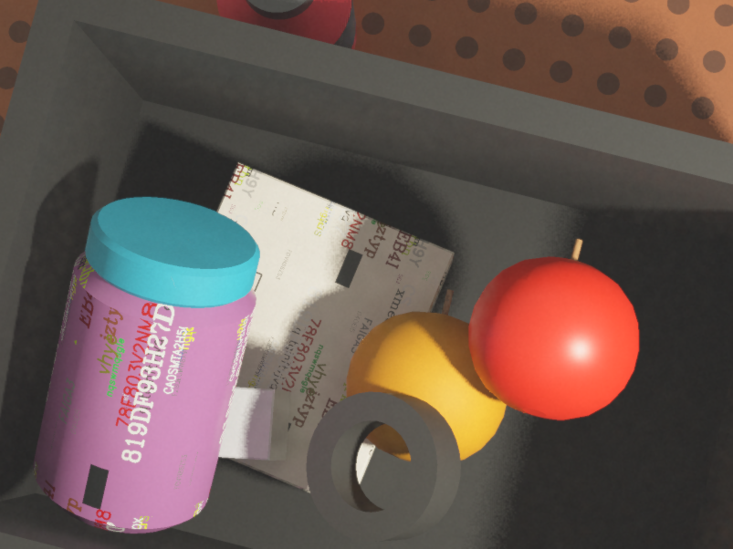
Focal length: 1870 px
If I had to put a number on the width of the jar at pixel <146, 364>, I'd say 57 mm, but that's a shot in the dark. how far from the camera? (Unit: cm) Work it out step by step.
Real span ≈ 6.4 cm
Endpoints: (57, 344), (235, 387)
Span in the image = sqrt((235 - 57)^2 + (387 - 344)^2) = 183 px
Depth = focal length * real span / span in the image = 1870 * 6.4 / 183 = 65.4 cm
